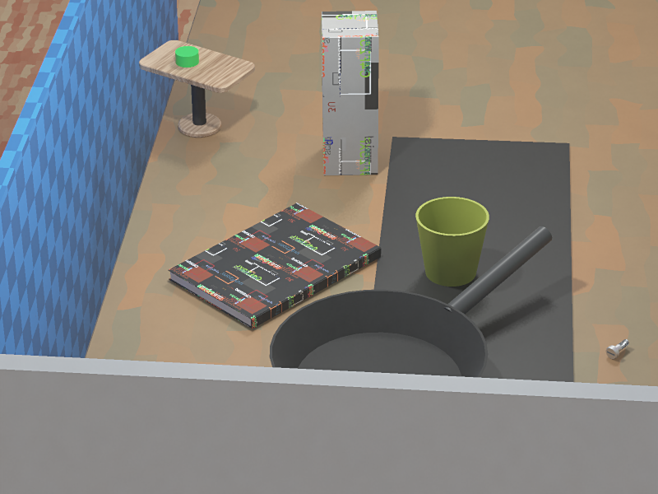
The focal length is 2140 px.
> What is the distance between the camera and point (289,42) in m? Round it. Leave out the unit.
3.1
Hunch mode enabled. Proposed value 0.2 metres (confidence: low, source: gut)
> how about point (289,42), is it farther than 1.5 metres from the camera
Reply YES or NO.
YES.
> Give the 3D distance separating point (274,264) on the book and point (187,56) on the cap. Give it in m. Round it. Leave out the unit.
0.4
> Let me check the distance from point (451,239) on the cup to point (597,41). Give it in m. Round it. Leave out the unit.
0.7
